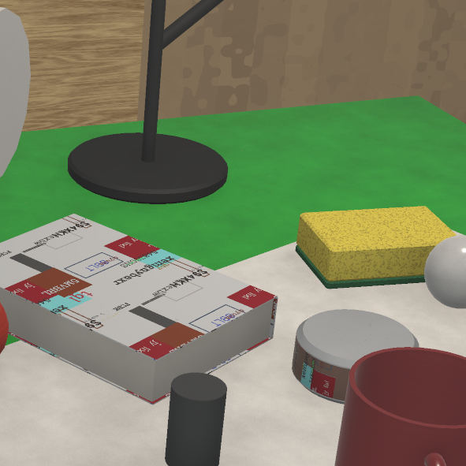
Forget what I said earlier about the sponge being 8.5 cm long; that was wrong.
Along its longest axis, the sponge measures 11.4 cm.
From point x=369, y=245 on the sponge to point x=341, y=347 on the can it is 17.7 cm.
